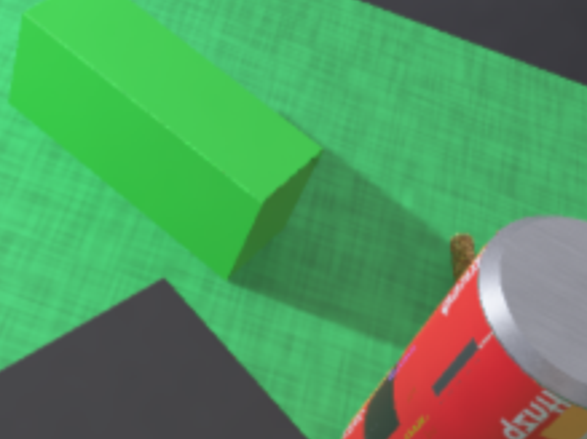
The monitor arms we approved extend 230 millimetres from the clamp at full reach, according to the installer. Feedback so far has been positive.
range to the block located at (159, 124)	406 millimetres.
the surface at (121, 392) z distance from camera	286 millimetres.
